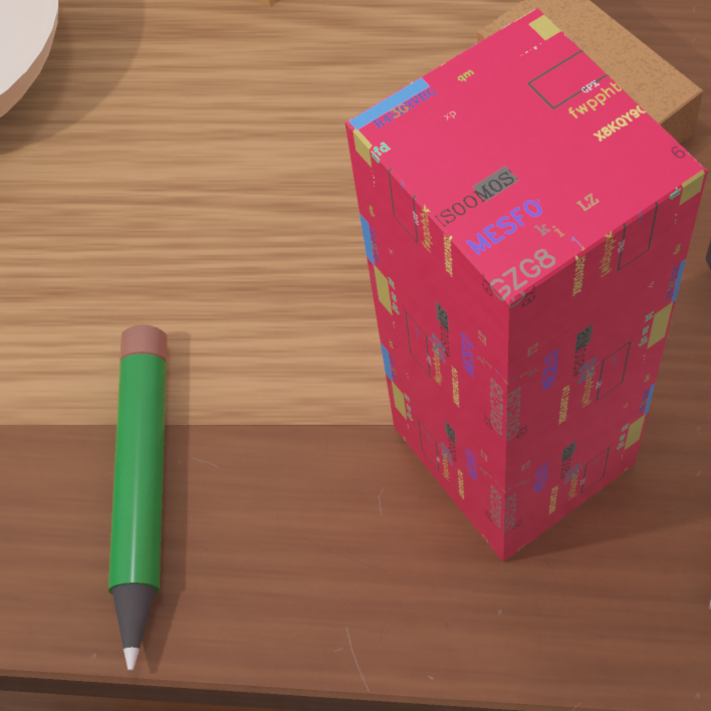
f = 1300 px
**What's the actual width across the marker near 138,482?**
2 cm.

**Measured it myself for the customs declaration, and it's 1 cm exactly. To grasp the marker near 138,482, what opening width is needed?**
1 cm.

